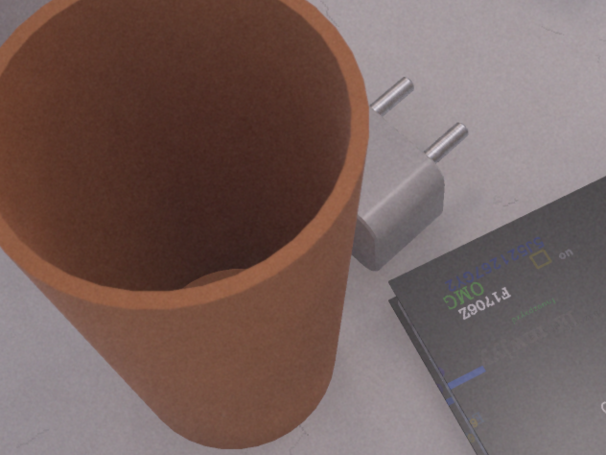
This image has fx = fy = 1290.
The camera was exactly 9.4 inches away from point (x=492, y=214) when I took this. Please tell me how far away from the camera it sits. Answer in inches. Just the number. 9.4
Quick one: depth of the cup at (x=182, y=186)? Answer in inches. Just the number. 8.3
